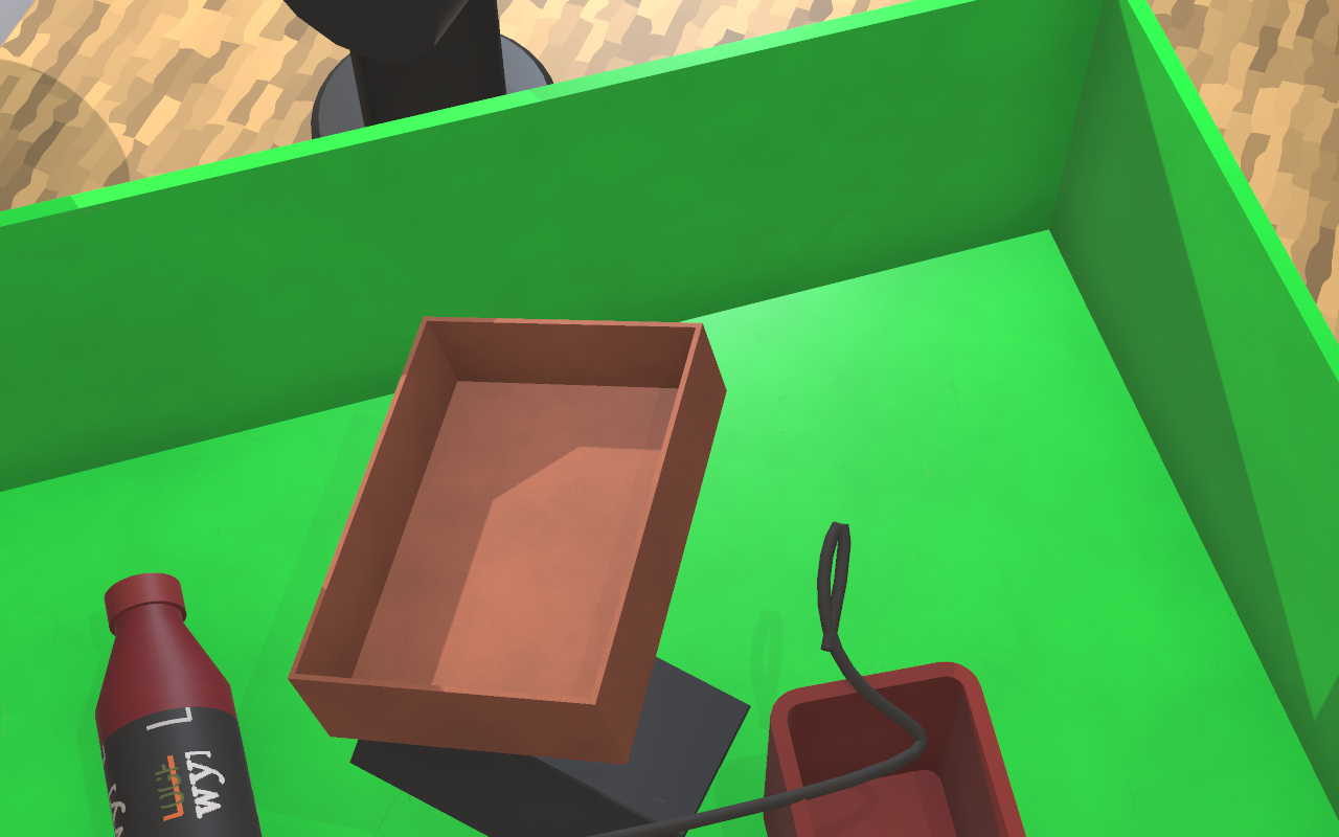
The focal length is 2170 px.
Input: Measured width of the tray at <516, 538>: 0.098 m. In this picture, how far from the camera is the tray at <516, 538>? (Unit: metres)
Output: 0.652 m
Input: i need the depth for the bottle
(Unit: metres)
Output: 0.668 m
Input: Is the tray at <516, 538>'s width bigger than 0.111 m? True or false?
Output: false
